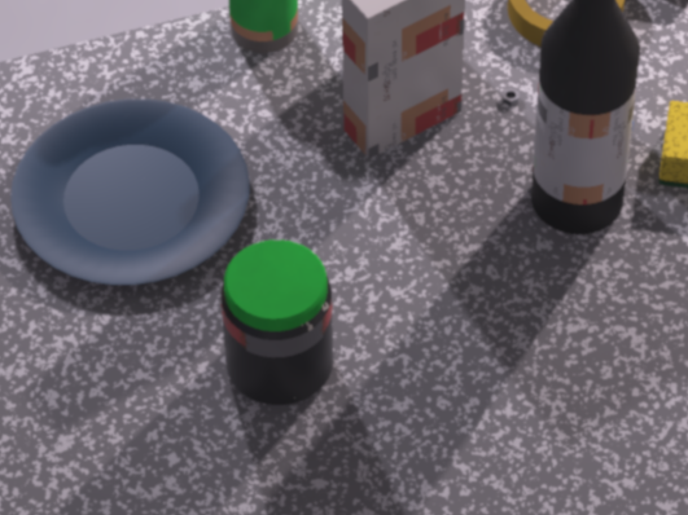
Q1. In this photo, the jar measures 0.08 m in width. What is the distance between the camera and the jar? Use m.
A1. 1.93

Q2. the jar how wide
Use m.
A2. 0.08

